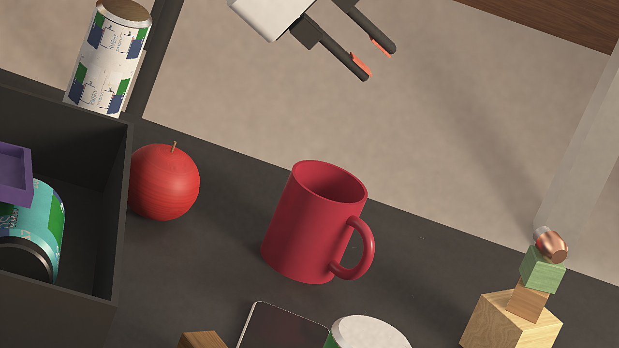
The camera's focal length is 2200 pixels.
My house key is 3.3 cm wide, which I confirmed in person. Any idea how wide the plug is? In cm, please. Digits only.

2

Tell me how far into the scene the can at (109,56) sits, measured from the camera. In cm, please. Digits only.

196

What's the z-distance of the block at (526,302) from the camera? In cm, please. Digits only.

189

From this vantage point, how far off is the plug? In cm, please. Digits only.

187

